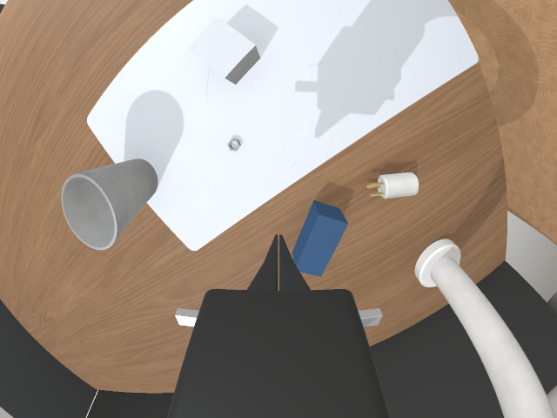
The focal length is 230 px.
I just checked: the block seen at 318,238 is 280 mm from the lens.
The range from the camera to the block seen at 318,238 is 280 mm.
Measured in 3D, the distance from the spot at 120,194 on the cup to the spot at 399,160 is 342 mm.
